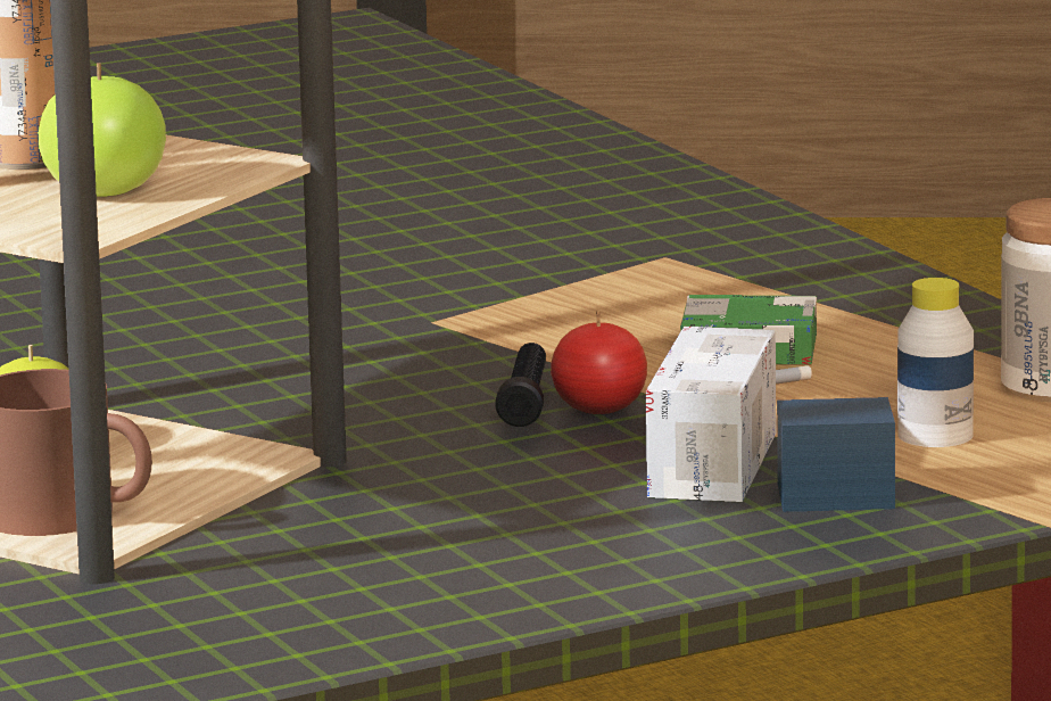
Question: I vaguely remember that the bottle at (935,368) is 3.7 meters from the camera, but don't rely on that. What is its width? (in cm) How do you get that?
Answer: Depth ≈ 307.9 cm
Edge pixels: (898, 362), (973, 362)
Size in pixels = 973 - 898 = 75 px
Focal length ≈ 4810 px
Actual size = depth · size in pixels / focal length = 307.9 · 75 / 4810 = 4.8 cm
